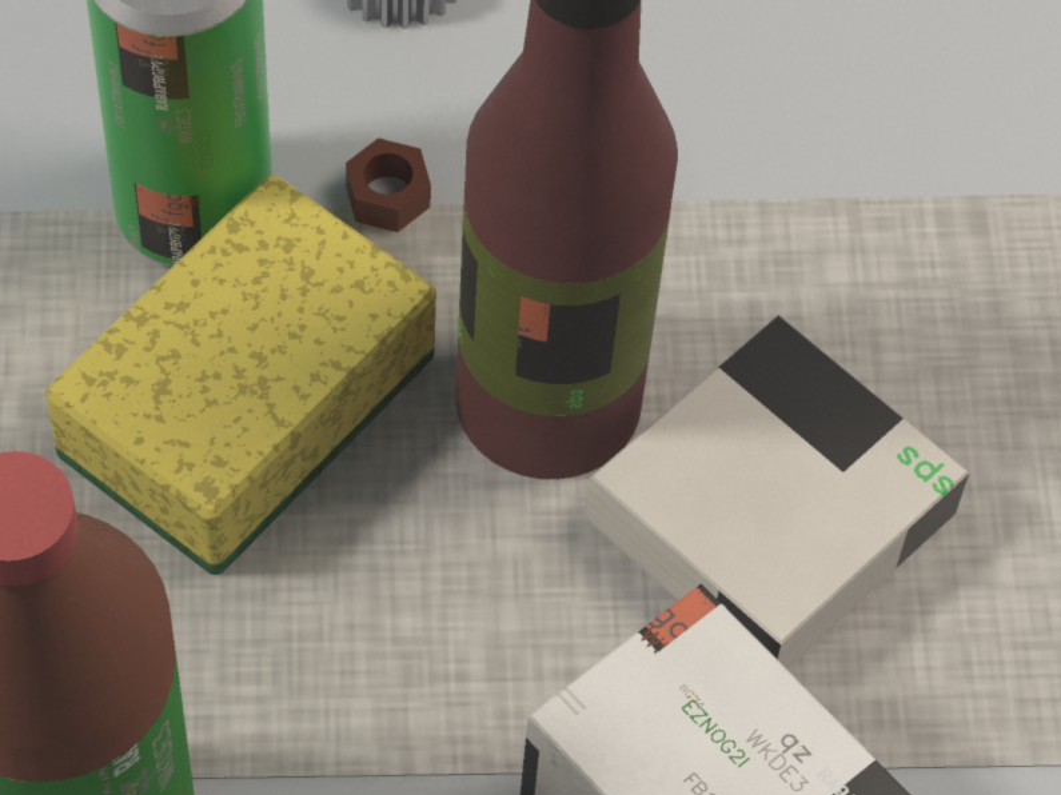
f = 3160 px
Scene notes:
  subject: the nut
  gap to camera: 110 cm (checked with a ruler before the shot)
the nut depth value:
110 cm
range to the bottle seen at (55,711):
82.8 cm
